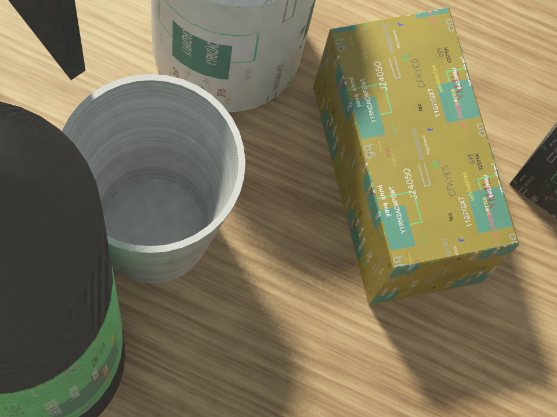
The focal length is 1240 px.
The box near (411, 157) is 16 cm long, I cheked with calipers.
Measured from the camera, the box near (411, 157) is 66.8 cm away.
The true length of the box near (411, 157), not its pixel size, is 16 cm.
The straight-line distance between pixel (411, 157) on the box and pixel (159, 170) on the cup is 15.3 cm.
